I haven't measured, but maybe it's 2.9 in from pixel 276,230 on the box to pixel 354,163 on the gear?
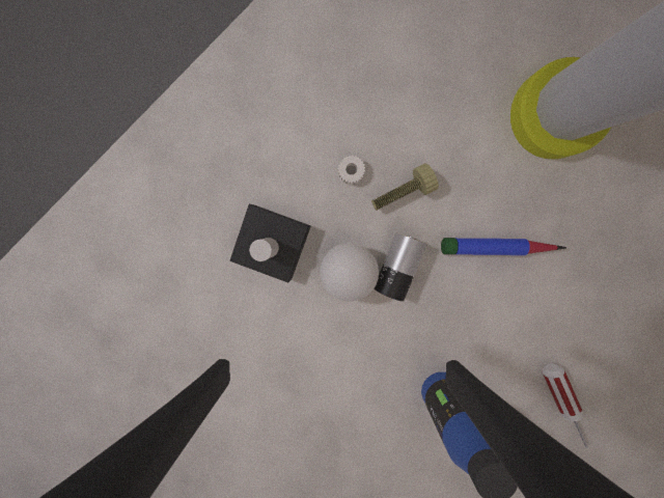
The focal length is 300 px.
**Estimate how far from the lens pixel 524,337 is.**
~12.5 in

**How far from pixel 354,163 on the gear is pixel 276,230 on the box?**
~4 in

